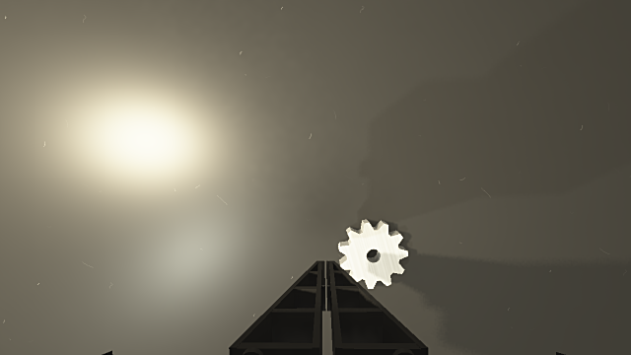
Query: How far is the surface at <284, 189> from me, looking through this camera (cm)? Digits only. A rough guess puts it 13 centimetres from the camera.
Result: 16.8
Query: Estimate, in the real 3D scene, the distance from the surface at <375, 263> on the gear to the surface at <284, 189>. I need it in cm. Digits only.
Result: 7.9
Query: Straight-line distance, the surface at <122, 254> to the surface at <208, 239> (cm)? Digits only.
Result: 6.3
